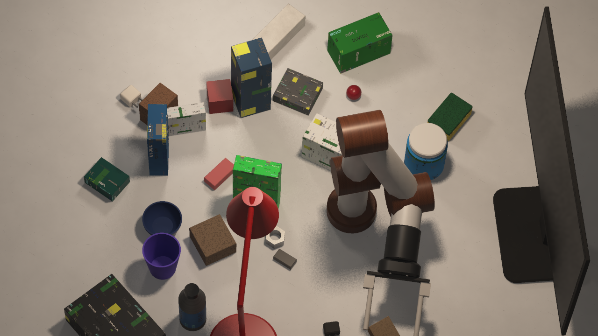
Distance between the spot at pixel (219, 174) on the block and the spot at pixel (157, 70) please ~30 centimetres
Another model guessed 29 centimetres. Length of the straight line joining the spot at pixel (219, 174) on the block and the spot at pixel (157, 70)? ~30 centimetres
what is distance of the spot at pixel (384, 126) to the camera ~426 centimetres
